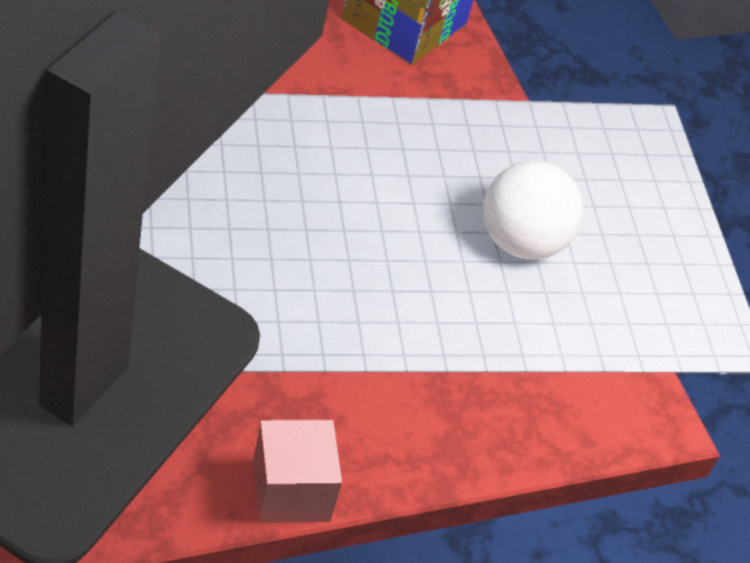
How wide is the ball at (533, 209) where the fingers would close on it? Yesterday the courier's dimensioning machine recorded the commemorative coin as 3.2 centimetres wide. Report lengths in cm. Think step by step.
Depth ≈ 103.4 cm
Edge pixels: (483, 210), (582, 210)
Size in pixels = 582 − 483 = 99 px
Focal length ≈ 1570 px
Physical size = depth × size in pixels / focal length = 103.4 × 99 / 1570 = 6.5 cm
